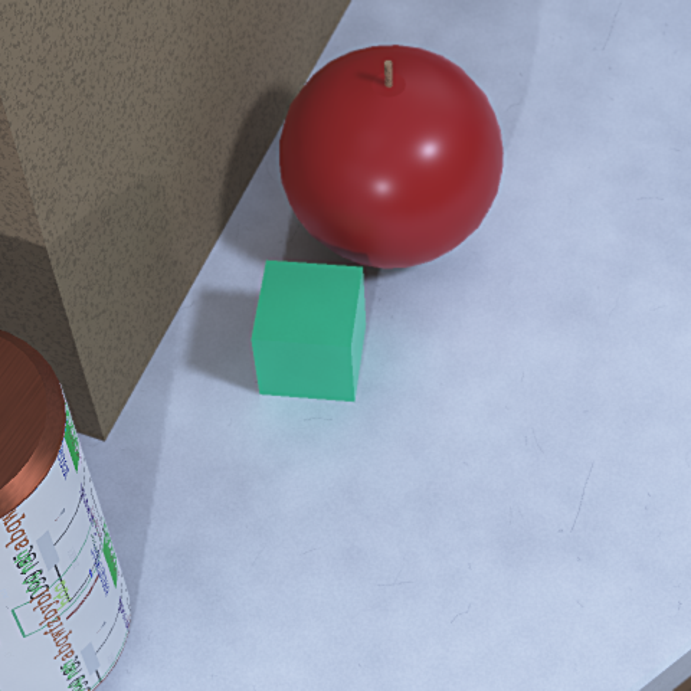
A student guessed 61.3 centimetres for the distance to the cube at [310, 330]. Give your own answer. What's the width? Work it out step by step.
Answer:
Distance from the camera ~ 56.3 cm
Edges: (254, 326), (363, 334)
Span in the image = sqrt((363 - 254)**2 + (334 - 326)**2) = 109 px
Focal length ~ 1710 px
Real span = distance from the camera * span in the image / focal length = 56.3 * 109 / 1710 = 3.6 cm
